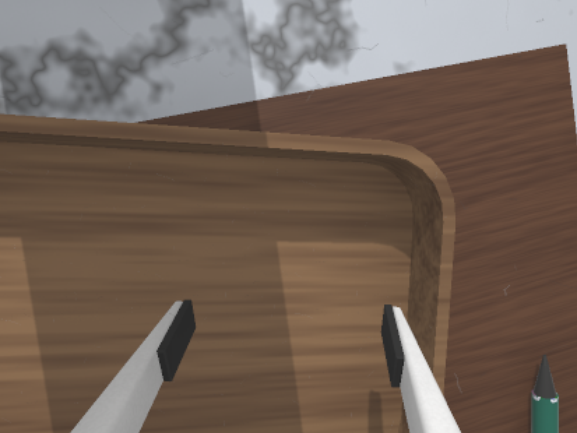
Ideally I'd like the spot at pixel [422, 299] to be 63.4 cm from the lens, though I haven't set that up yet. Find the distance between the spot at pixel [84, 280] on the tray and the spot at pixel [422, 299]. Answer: 12.5 cm
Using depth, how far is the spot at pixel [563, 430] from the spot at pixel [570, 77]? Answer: 16.5 cm
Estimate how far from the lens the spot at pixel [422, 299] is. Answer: 14.4 cm
